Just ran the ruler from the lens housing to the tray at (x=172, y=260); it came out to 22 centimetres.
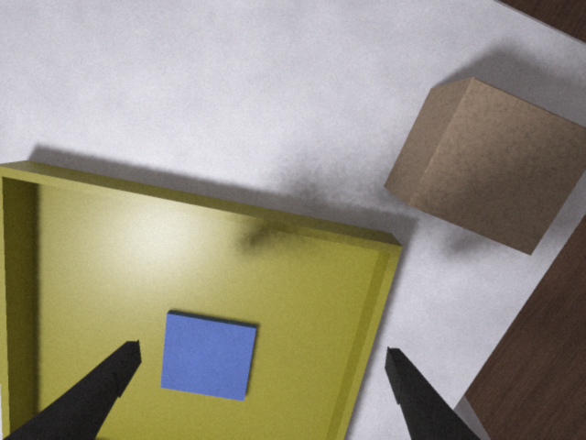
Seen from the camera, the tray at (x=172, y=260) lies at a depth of 22 centimetres.
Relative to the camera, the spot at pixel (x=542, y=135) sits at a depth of 14.9 centimetres.
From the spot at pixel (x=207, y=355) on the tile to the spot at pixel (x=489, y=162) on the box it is 20.1 centimetres.
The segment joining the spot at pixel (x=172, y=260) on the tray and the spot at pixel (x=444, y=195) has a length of 16.2 centimetres.
